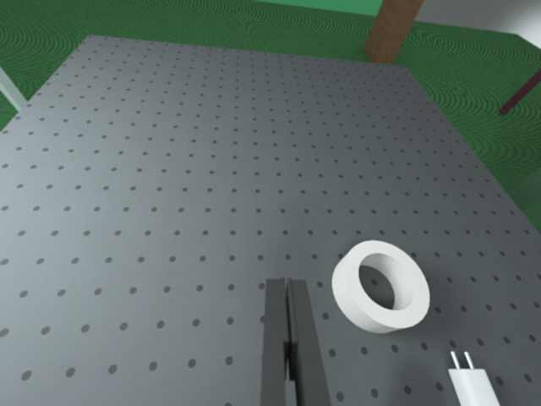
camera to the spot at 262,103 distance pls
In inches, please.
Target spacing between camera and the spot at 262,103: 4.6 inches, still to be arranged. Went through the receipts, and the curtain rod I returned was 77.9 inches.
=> Approximately 23.6 inches.
